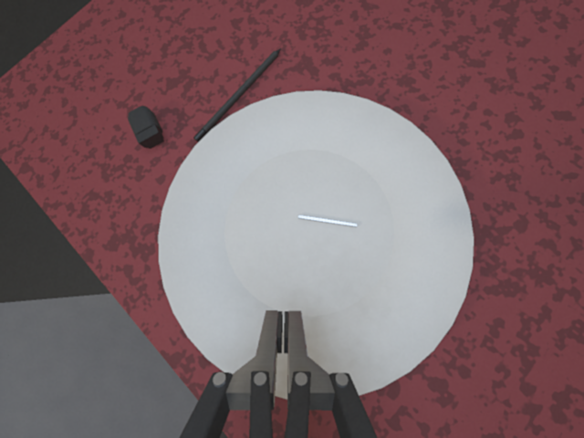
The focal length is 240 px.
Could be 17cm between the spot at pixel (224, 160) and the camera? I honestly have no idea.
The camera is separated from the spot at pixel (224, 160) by 23cm.
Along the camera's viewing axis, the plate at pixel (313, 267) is 20cm out.
